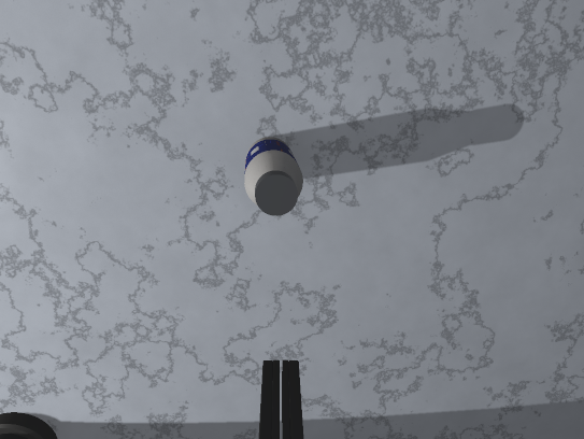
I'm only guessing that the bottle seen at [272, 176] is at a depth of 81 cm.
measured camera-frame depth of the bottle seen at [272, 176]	28 cm.
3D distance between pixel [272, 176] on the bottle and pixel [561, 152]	32 cm.
